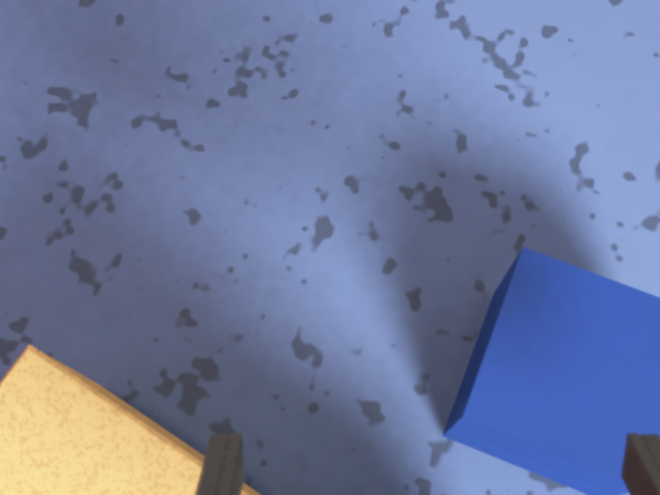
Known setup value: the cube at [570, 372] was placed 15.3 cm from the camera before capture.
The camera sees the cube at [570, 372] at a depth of 15.3 cm.
